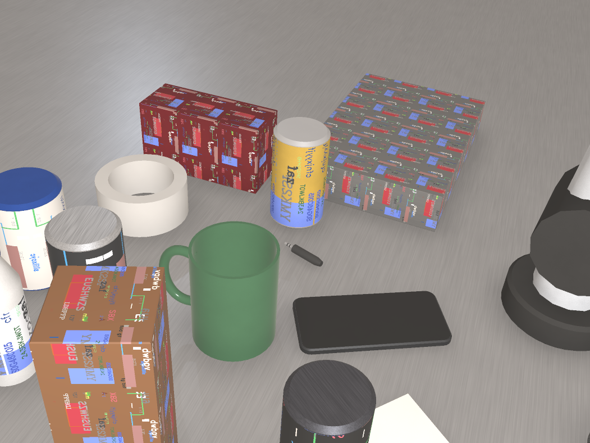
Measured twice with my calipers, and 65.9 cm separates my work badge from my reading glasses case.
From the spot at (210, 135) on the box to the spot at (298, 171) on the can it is 14.7 cm.
